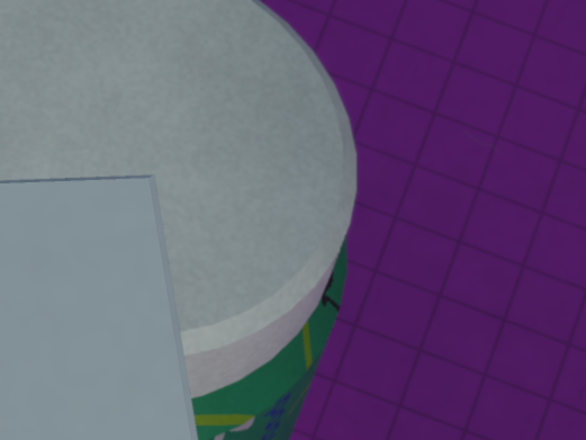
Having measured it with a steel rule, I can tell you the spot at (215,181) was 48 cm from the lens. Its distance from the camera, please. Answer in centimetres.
48 cm
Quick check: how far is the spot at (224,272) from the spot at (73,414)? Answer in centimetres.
11 cm
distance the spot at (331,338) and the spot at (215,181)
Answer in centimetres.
14 cm
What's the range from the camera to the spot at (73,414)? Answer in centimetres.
37 cm
